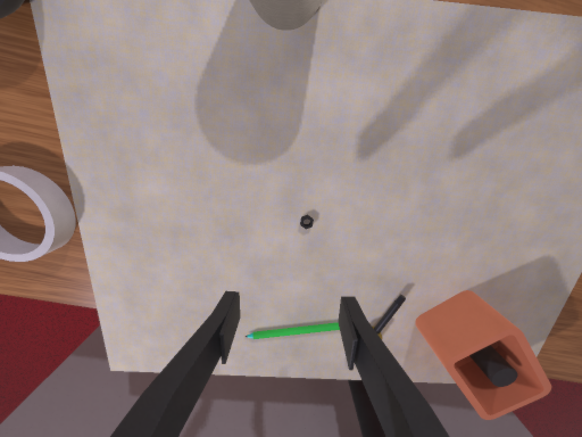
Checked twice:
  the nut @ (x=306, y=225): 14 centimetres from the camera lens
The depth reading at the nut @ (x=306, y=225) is 14 centimetres.
